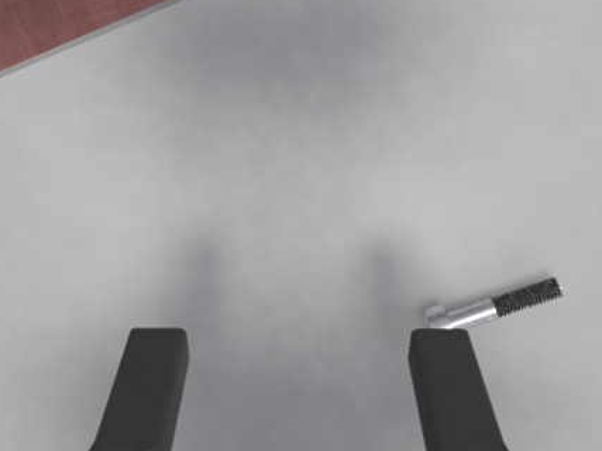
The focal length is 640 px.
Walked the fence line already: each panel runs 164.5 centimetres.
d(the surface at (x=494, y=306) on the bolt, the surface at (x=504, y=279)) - 1 centimetre
